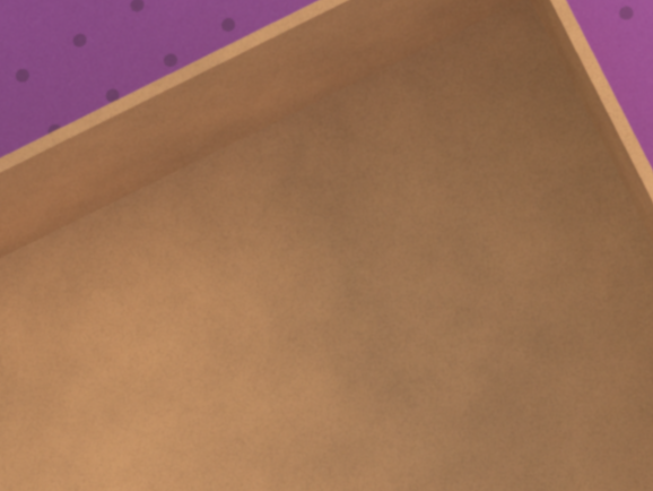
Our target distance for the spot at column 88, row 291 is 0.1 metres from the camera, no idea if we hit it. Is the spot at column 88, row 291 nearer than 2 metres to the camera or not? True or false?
true
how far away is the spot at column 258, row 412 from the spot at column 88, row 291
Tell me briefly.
Roughly 0.1 metres in a straight line.
